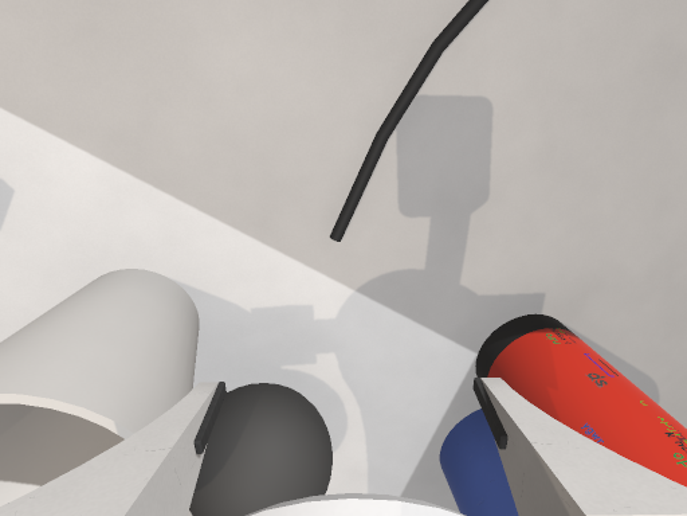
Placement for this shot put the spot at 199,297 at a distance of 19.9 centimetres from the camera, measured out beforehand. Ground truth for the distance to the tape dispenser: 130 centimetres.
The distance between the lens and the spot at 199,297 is 19.9 centimetres.
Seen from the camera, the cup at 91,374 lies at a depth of 11.2 centimetres.
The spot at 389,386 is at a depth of 23.7 centimetres.
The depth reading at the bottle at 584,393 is 17.5 centimetres.
